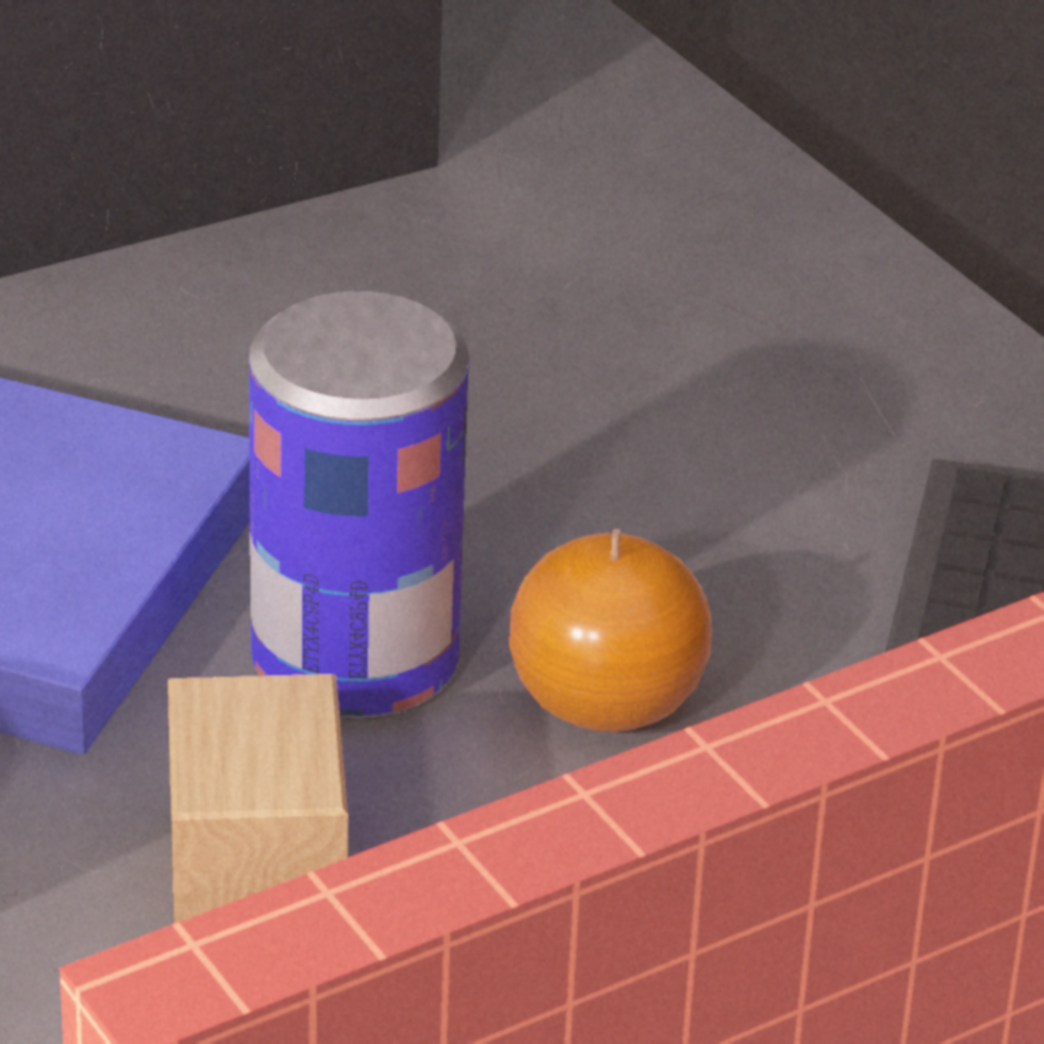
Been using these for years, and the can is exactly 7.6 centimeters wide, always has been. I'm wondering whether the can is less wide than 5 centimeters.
No
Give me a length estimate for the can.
About 15.6 centimeters
